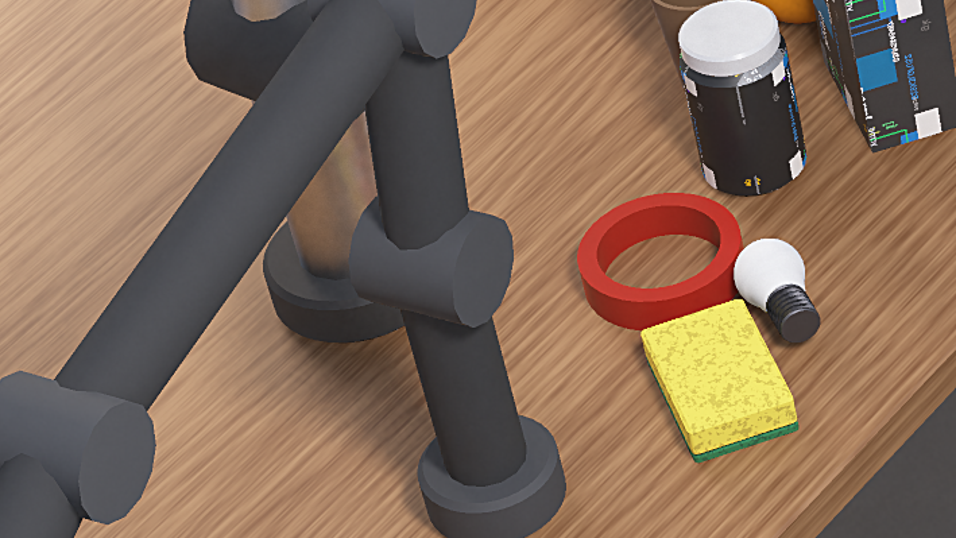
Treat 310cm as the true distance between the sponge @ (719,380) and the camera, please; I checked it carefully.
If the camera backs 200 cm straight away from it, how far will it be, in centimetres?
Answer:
510 cm
